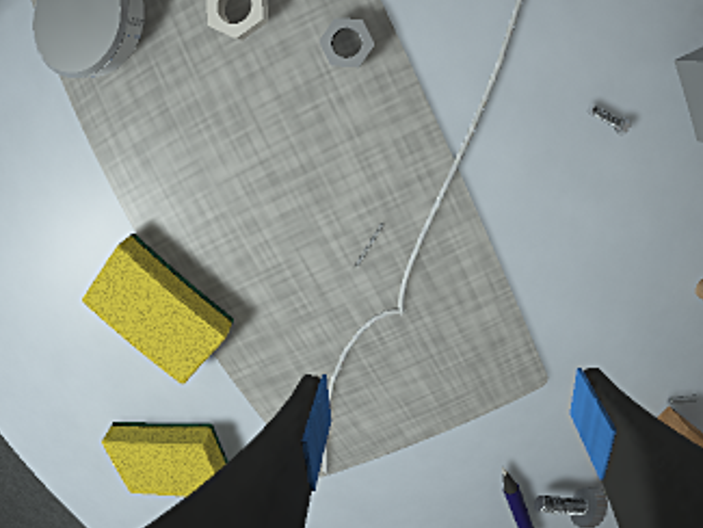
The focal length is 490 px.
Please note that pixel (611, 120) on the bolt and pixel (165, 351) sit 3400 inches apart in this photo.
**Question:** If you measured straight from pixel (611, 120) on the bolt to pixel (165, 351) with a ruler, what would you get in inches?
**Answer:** 3400 inches can't be right. It looks like about 15.4 inches.

